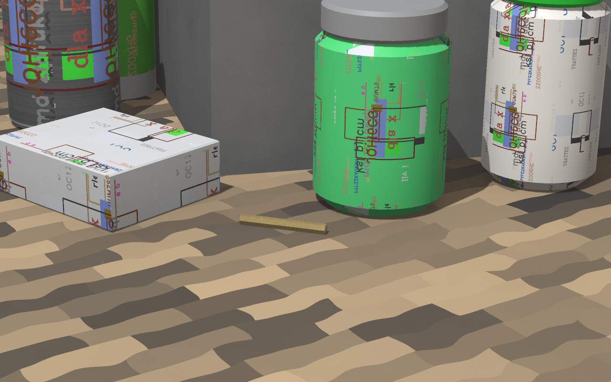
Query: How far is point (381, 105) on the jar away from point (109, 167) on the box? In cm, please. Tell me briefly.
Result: 13 centimetres or so.
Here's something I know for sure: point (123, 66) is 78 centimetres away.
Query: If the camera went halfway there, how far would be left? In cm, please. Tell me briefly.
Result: That comes to 39 centimetres.
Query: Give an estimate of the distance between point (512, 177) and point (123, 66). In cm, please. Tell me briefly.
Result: Straight line: 26.7 centimetres.
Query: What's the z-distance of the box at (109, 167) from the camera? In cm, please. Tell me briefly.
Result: The camera is 58 centimetres from the box at (109, 167).
